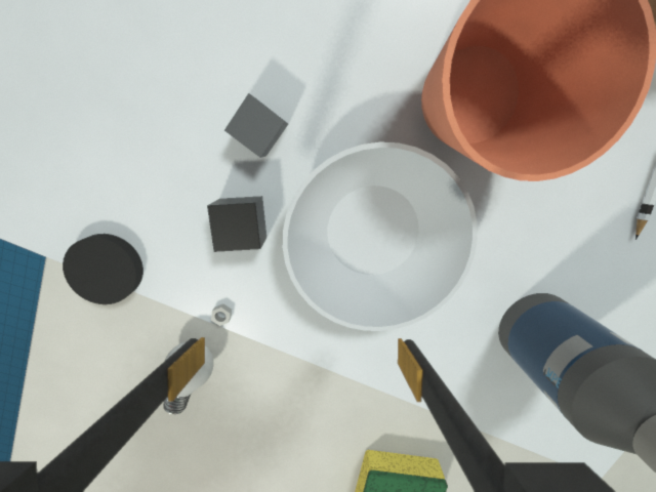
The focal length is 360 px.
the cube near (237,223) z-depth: 21.9cm.
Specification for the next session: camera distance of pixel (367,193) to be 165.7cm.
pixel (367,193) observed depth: 24.1cm.
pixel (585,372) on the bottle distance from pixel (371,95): 20cm.
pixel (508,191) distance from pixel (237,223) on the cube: 18.2cm.
